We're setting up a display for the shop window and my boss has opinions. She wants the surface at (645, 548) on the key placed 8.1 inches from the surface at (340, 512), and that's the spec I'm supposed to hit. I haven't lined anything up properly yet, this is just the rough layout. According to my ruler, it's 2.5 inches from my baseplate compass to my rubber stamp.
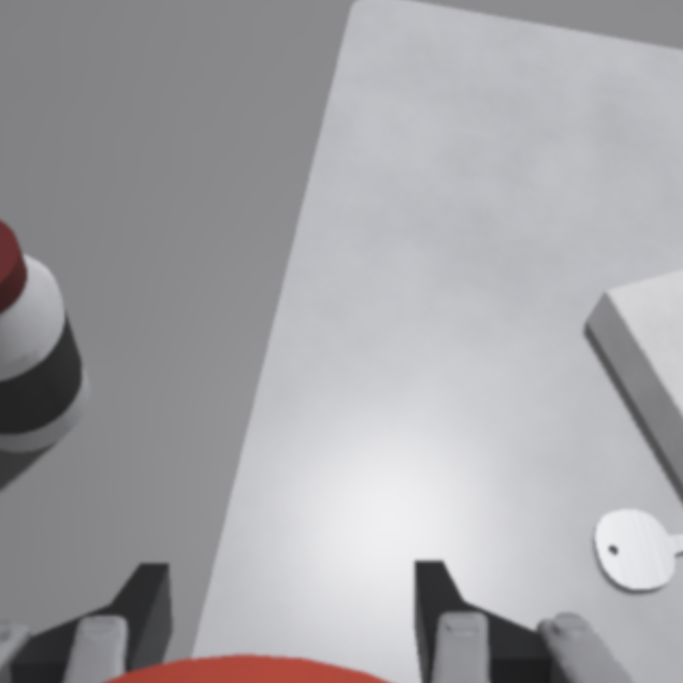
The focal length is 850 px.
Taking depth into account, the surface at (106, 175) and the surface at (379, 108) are 5.3 inches apart.
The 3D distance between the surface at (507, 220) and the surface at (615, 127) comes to 3.5 inches.
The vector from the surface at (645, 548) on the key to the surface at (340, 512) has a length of 4.3 inches.
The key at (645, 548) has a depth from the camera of 12.1 inches.
